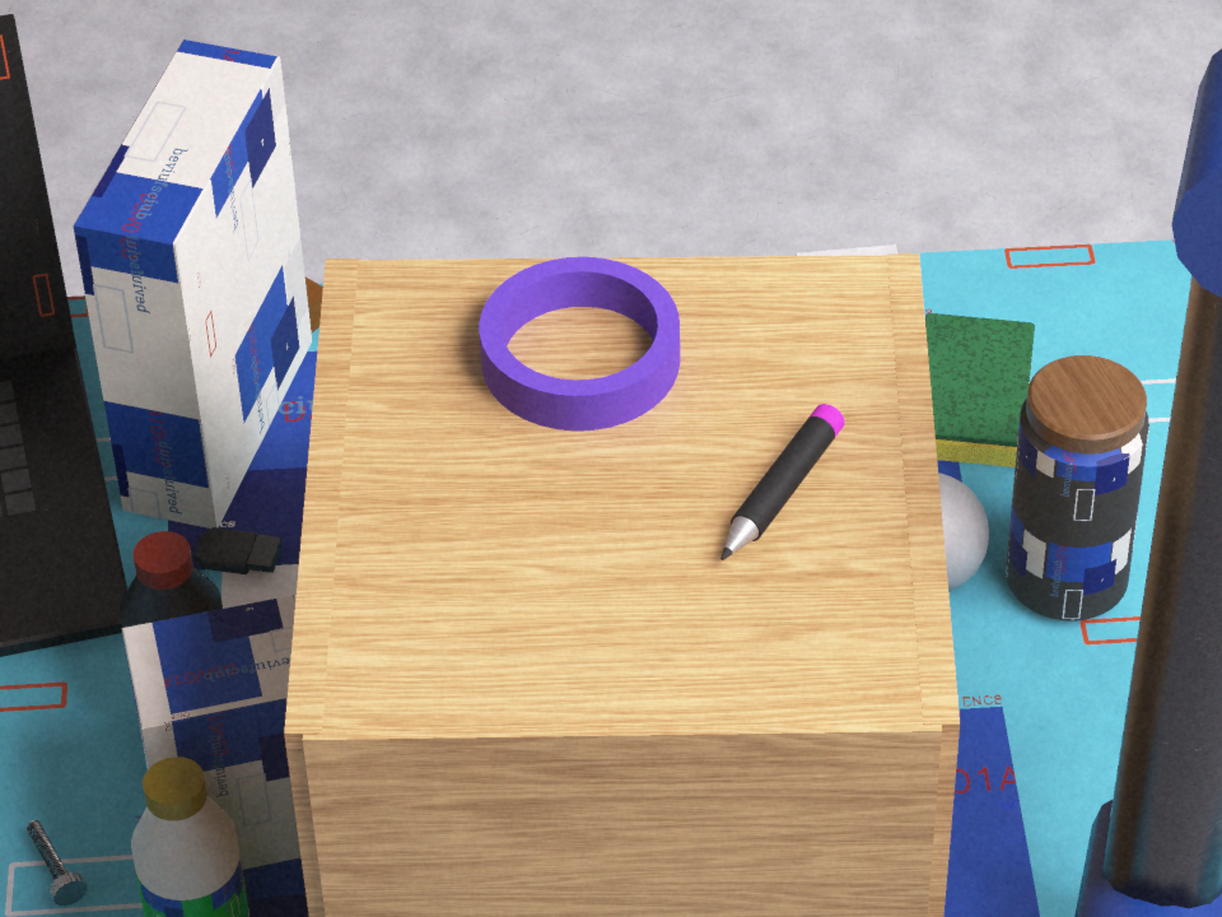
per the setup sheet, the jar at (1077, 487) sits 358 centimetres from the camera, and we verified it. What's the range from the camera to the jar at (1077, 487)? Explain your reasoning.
Depth = 358.0 cm (given)
Answer: 358.0 cm
